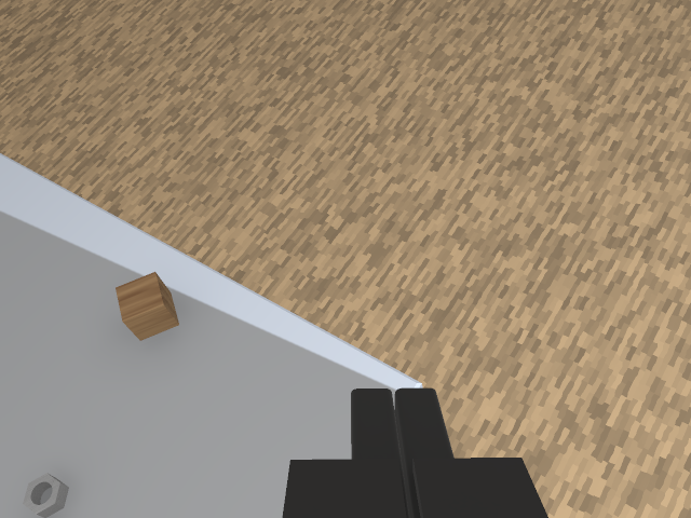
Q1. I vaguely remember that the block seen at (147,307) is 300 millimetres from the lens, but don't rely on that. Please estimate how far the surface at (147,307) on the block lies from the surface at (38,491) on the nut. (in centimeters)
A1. Roughly 11.8 cm

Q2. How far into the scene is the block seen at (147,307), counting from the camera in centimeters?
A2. Roughly 41.1 cm

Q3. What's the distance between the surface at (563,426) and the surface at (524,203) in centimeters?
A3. Roughly 44.5 cm

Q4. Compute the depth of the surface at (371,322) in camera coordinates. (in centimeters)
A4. Roughly 122.4 cm

